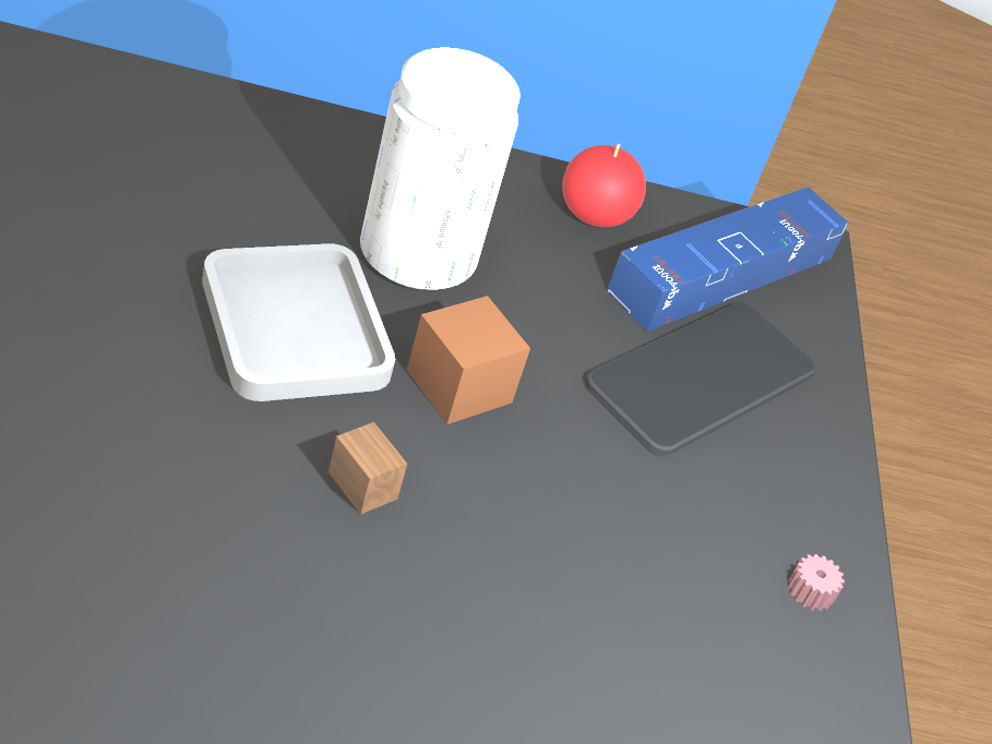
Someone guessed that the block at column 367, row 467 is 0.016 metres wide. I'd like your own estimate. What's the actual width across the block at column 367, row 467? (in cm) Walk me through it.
Depth ≈ 85.8 cm
Opposite edges: (341, 487), (393, 447)
Span in the image = √((393 - 341)² + (487 - 447)²) = 66 px
Focal length ≈ 1520 px
Actual span = depth · span in the image / focal length = 85.8 · 66 / 1520 = 3.7 cm
